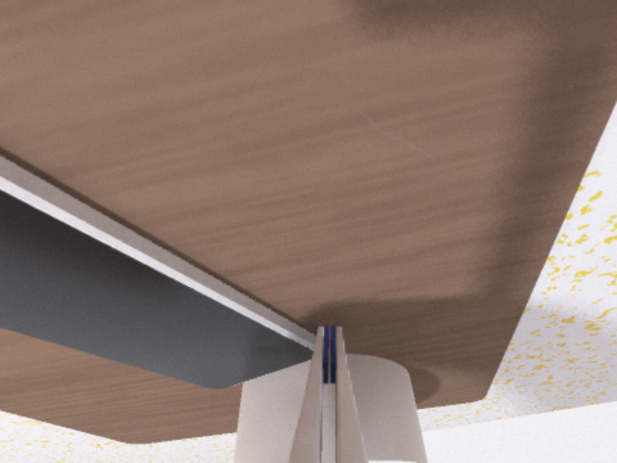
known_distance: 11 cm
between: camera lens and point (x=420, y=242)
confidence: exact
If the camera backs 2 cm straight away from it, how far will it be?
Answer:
13 cm
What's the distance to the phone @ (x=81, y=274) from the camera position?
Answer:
10.7 cm
